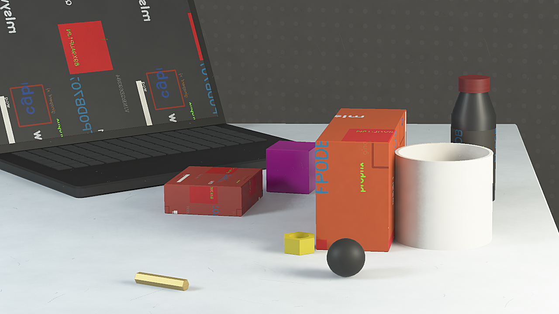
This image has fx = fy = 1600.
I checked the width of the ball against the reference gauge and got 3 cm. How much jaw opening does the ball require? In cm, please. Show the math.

True size = 3.0 cm (as stated)
No estimate is needed, so the answer is 3.0 cm.
